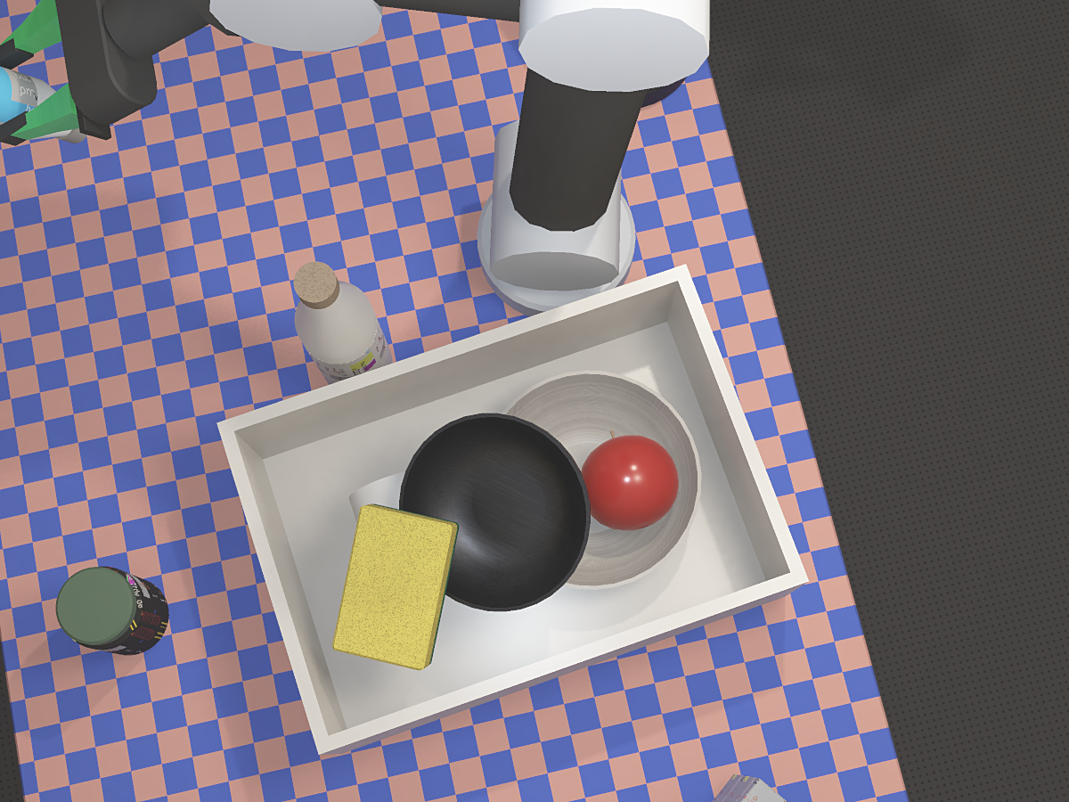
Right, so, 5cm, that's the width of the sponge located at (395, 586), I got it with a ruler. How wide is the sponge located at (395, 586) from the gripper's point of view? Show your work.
Real span ≈ 5.0 cm (your figure)
Answer: 5.0 cm
